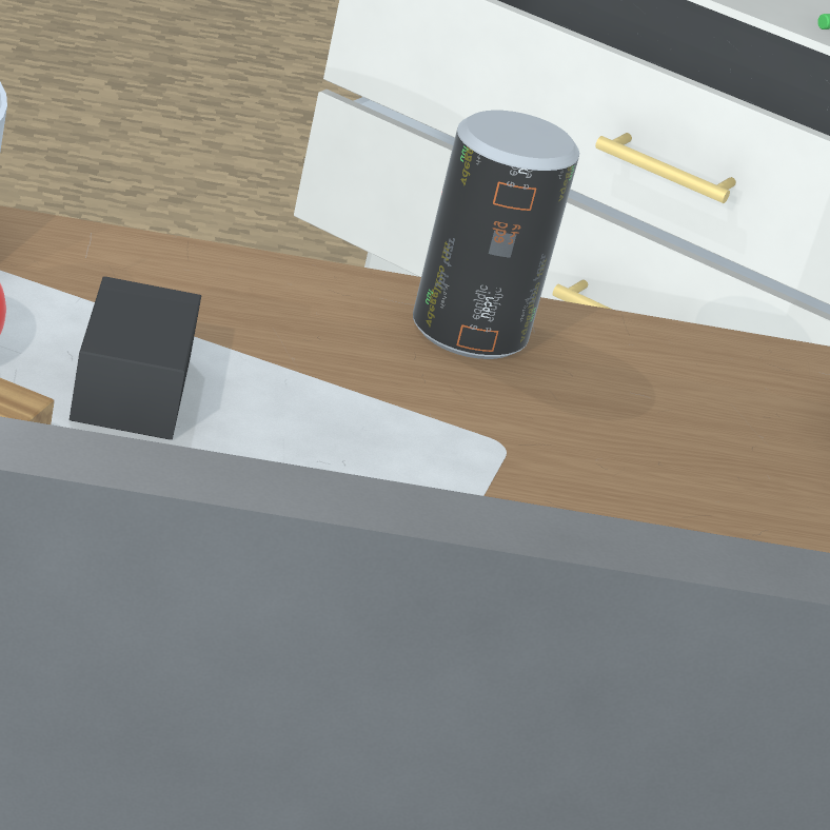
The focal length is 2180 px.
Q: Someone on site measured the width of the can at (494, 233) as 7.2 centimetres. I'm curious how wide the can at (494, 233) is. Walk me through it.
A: True size = 7.2 cm (from the question)
There's nothing to calculate: the width is 7.2 cm.
